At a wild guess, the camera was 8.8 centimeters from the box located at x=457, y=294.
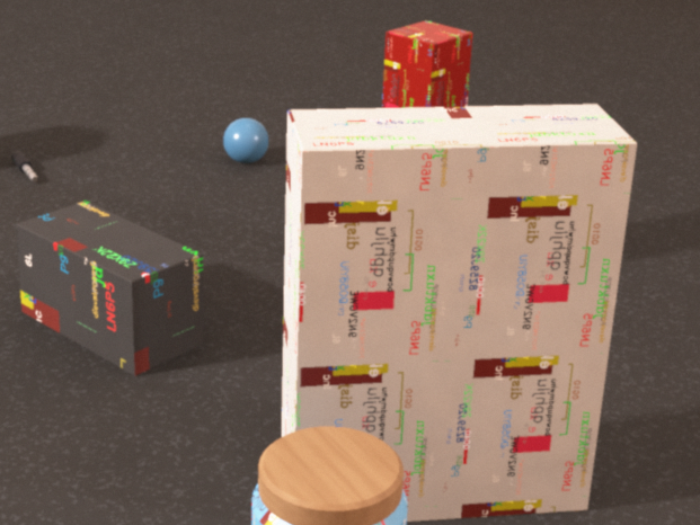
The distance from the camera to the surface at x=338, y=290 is 65.6 centimeters.
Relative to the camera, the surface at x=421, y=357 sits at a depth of 68.1 centimeters.
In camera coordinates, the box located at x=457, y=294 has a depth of 66.8 centimeters.
